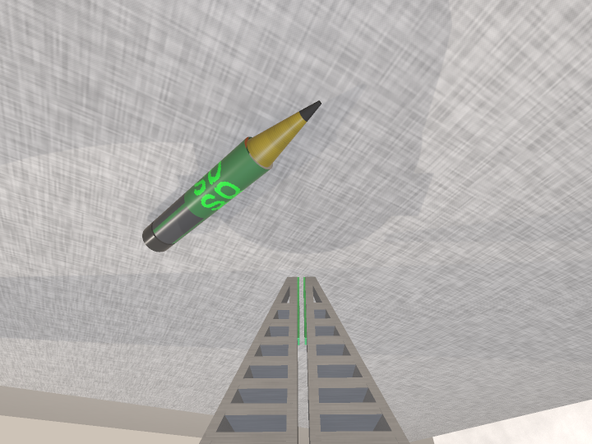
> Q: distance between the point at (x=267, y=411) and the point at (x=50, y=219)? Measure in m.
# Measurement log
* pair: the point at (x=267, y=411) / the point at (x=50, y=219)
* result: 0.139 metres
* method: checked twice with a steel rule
As the crow flies, the point at (x=267, y=411) to the point at (x=50, y=219) is 0.139 m.
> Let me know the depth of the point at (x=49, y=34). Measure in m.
Measured from the camera, the point at (x=49, y=34) is 0.094 m away.
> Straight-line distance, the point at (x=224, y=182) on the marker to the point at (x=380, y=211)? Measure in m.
A straight line from the point at (x=224, y=182) on the marker to the point at (x=380, y=211) would be 0.073 m long.
